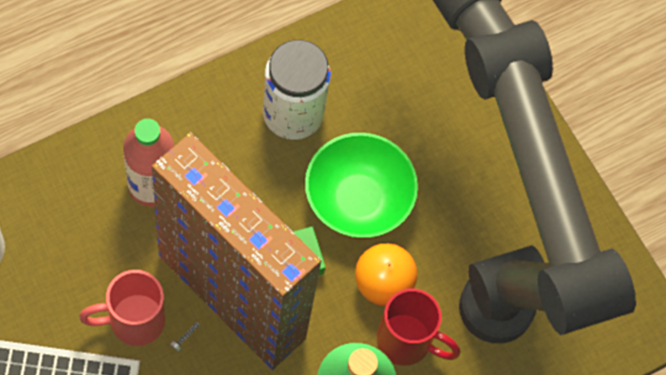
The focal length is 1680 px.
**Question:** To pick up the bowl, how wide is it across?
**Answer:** My estimate is 0.14m.

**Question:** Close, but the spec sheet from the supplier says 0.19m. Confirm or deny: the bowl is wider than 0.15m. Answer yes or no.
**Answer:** Yes.

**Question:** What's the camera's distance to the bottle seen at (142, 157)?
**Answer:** 2.77m from the camera.

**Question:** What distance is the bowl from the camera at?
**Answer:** The camera is 2.96m from the bowl.

